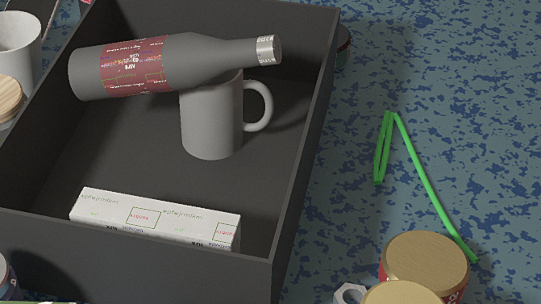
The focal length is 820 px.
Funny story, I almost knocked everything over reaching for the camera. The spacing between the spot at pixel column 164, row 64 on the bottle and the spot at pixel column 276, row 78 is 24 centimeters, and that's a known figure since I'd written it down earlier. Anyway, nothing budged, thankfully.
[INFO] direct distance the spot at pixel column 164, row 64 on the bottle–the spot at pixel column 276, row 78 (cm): 24
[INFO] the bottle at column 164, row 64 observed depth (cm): 77
